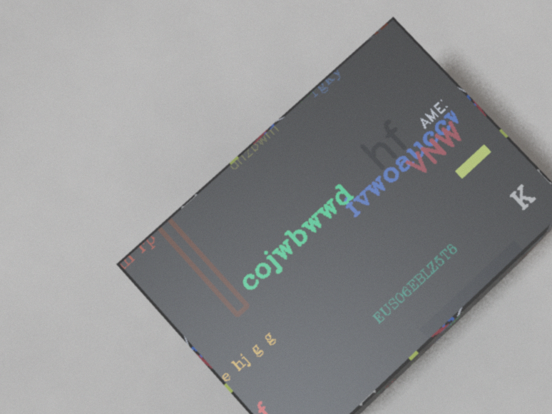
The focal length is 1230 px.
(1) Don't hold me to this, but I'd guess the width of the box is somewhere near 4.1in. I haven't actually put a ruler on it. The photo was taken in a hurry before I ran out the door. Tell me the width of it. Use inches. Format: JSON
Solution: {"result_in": 3.6}
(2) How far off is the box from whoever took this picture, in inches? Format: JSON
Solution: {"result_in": 11.9}
